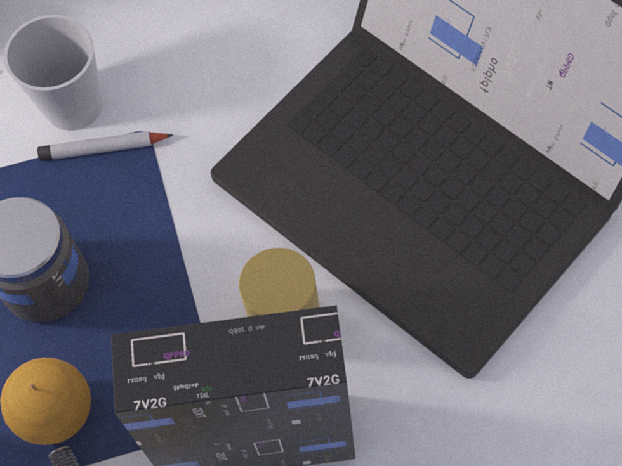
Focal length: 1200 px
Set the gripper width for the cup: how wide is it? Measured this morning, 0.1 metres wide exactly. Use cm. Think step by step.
True span ≈ 10.0 cm (as stated)
There's nothing to calculate: the width is 10.0 cm.
